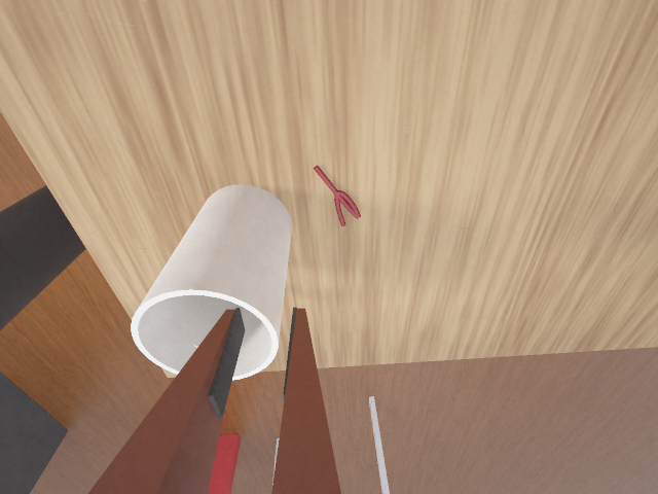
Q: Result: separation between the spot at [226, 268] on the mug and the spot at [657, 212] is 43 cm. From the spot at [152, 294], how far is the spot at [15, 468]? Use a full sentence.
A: Measured point to point, the spot at [152, 294] and the spot at [15, 468] are 347.7 cm apart.
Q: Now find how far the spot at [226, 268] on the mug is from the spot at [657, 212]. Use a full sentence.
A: Measured point to point, the spot at [226, 268] on the mug and the spot at [657, 212] are 43 cm apart.
